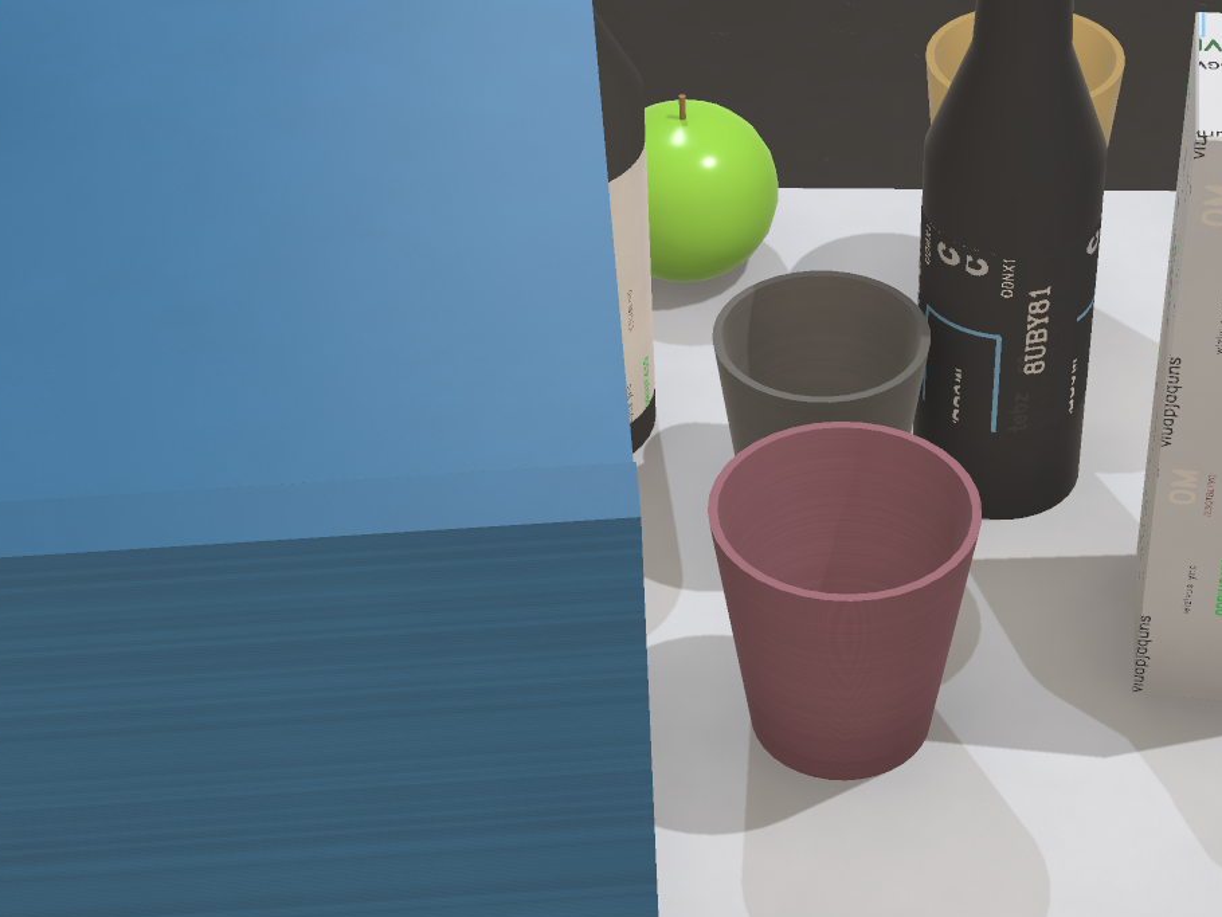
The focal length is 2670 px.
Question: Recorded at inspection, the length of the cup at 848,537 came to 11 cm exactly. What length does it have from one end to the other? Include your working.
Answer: True size = 11.0 cm, as given
Answer: 11.0 cm
